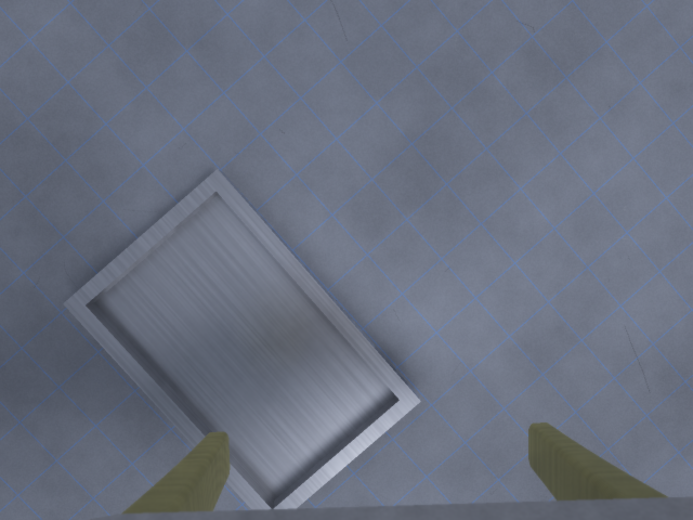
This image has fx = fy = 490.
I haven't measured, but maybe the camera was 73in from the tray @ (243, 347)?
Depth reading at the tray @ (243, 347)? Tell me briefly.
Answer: Maybe 8.4in.
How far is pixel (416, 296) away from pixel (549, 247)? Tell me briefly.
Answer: roughly 2.5in
